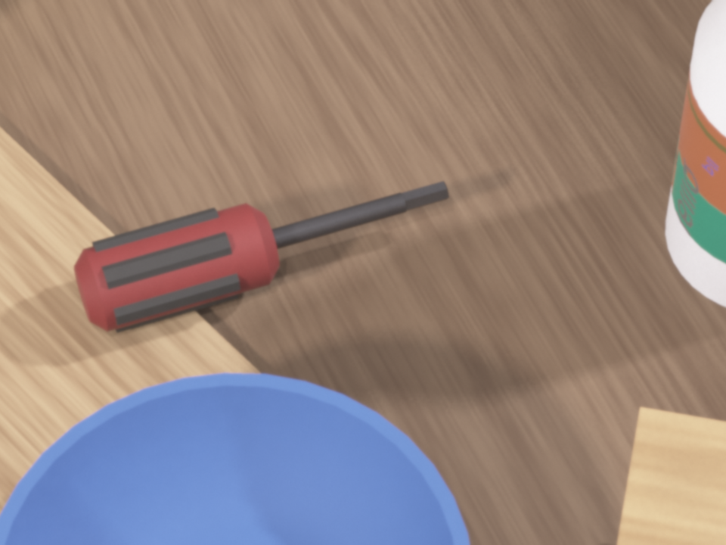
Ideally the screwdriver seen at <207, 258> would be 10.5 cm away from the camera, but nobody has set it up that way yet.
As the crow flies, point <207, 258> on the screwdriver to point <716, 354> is 11.1 cm.
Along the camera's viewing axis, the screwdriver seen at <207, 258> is 49.8 cm out.
